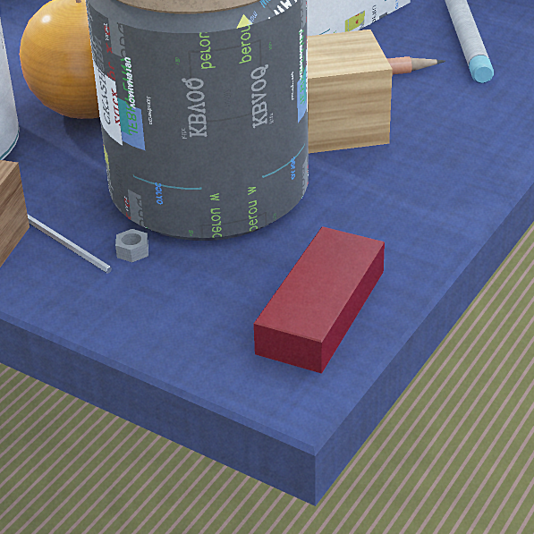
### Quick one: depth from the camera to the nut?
Approx. 51.2 cm

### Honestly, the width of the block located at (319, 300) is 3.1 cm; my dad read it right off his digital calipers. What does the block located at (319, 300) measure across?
3.1 cm

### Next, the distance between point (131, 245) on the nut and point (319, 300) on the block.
Approx. 9.1 cm

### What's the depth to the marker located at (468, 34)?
Approx. 64.9 cm

